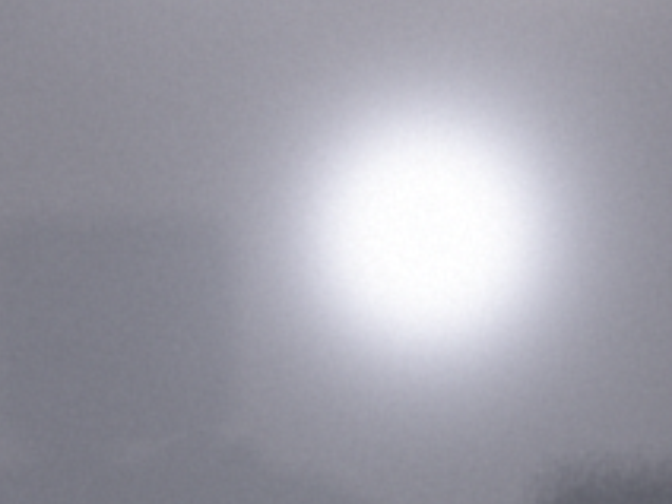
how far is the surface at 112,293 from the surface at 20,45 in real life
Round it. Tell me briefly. Measured in 3D, the distance from the surface at 20,45 to the surface at 112,293 is 0.06 m.
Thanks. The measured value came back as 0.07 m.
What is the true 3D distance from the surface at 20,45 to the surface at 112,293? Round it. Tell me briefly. As the crow flies, the surface at 20,45 to the surface at 112,293 is 0.07 m.
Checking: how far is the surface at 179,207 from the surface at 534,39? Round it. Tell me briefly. The 3D distance between the surface at 179,207 and the surface at 534,39 comes to 0.11 m.
